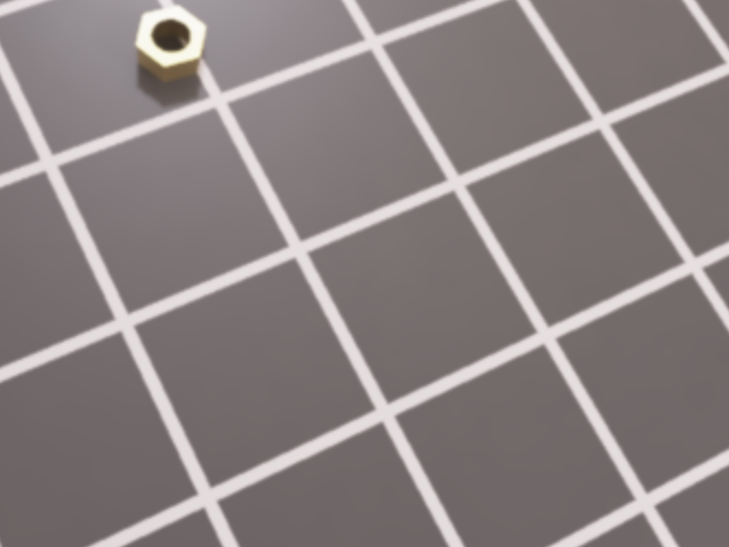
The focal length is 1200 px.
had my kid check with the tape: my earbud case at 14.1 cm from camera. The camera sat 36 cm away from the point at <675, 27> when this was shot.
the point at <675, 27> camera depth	36 cm
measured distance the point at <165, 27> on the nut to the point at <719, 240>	16.3 cm
